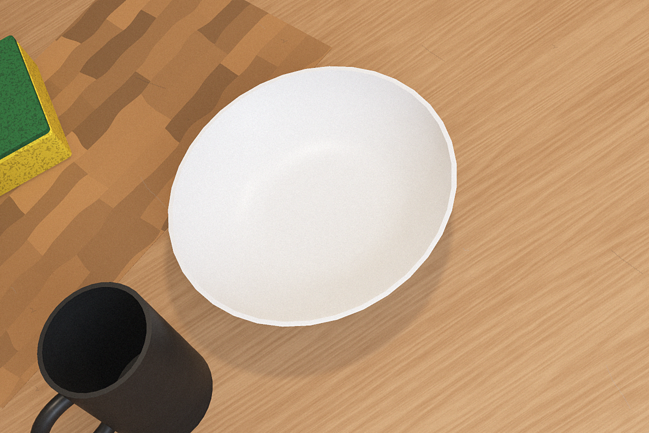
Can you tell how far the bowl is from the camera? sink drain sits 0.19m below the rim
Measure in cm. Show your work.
Actual size ≈ 18.4 cm
Opposite edges: (193, 285), (431, 107)
Apparent size = √((431 - 193)² + (285 - 107)²) = 297 px
Focal length ≈ 980 px
Depth = focal length · actual size / apparent size = 980 · 18.4 / 297 = 60.7 cm
